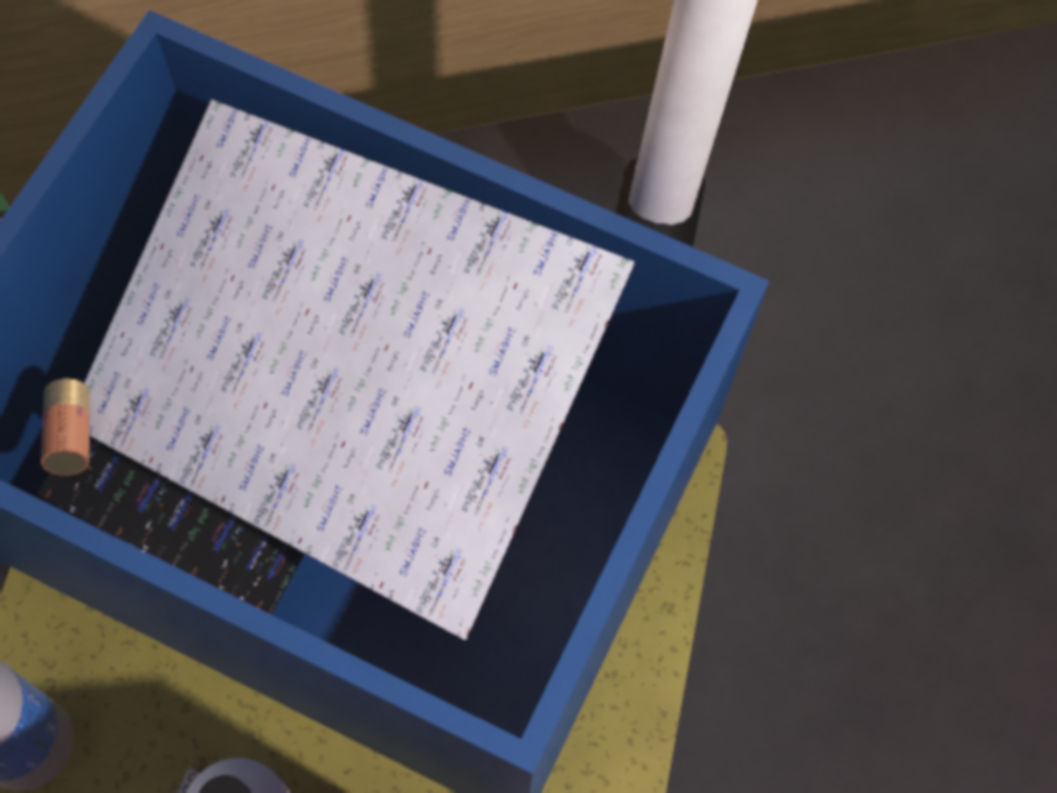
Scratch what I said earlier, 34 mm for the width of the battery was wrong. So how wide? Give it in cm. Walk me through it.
Distance from the camera ~ 88.9 cm
Endpoints: (44, 427), (88, 428)
Size in pixels = sqrt((88 - 44)**2 + (428 - 427)**2) = 44 px
Focal length ~ 1560 px
Physical size = distance from the camera * size in pixels / focal length = 88.9 * 44 / 1560 = 2.5 cm
